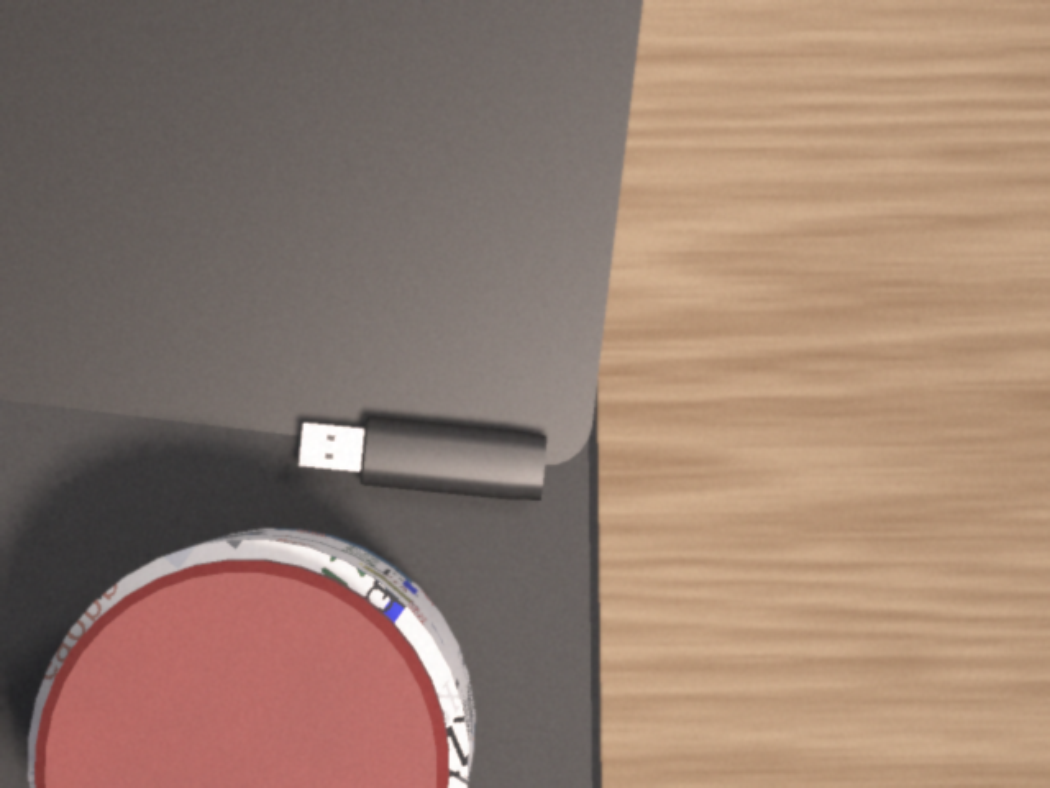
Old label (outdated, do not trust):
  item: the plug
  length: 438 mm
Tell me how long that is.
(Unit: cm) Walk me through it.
Depth ≈ 87.7 cm
Opposite edges: (300, 444), (543, 468)
Size in pixels = √((543 - 300)² + (468 - 444)²) = 244 px
Focal length ≈ 4590 px
True size = depth × size in pixels / focal length = 87.7 × 244 / 4590 = 4.7 cm
